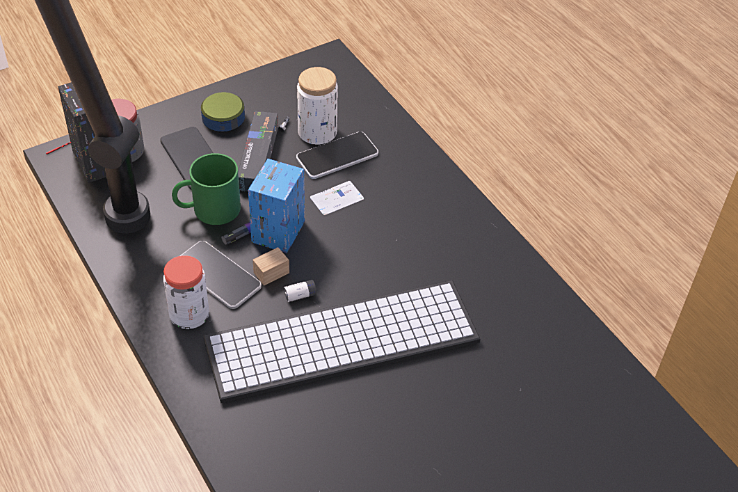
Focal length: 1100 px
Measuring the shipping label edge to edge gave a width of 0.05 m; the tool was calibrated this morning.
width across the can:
0.08 m
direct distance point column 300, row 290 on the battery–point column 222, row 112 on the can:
0.46 m
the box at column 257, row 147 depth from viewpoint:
2.06 m
